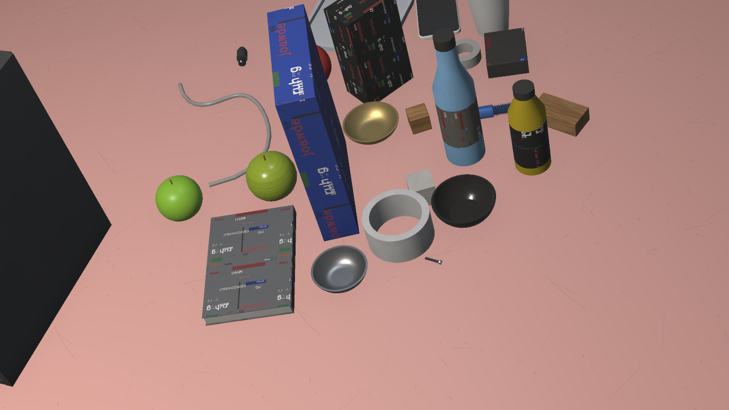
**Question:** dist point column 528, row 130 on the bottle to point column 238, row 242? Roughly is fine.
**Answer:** roughly 0.5 m

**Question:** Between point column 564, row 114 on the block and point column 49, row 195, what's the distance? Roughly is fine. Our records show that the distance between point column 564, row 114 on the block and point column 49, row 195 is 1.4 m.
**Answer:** 1.4 m

